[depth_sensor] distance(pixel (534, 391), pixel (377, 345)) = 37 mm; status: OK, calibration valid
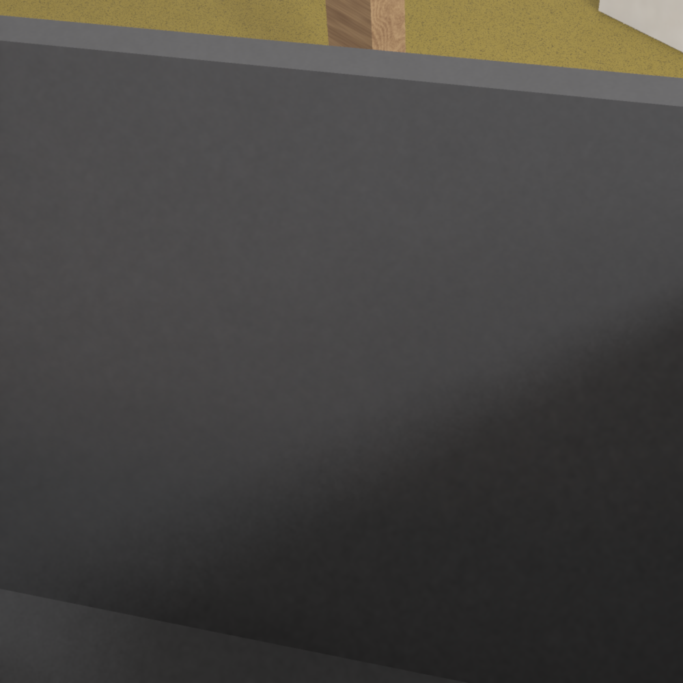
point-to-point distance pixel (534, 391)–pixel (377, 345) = 37 mm
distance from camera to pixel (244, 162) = 236 mm
